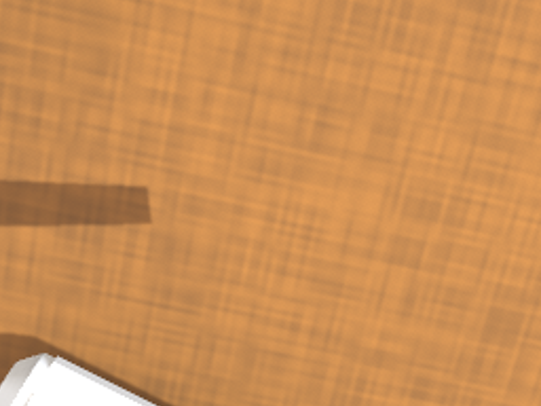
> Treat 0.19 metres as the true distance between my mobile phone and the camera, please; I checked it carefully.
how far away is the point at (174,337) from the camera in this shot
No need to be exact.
Maybe 0.16 metres.
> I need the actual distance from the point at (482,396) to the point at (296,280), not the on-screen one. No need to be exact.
It's about 0.04 metres.
